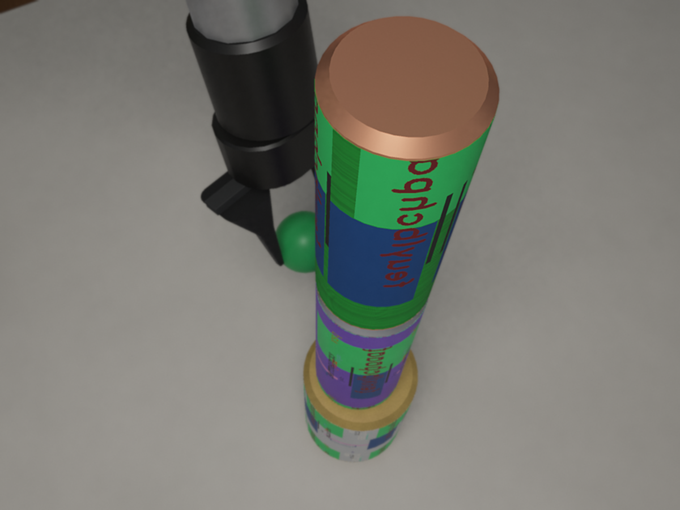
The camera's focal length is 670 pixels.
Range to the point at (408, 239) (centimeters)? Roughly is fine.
22 cm.

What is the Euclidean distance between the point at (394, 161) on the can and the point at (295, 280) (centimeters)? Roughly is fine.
Around 40 cm.

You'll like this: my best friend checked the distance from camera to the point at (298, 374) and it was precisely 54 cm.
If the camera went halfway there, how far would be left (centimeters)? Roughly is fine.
Going by the figure you gave, it's 27 cm.

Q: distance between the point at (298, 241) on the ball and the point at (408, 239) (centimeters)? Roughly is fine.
Straight line: 22 cm.

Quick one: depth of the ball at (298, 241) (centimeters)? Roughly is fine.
44 cm from the camera.

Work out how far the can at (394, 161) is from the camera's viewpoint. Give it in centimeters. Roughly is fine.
18 cm from the camera.

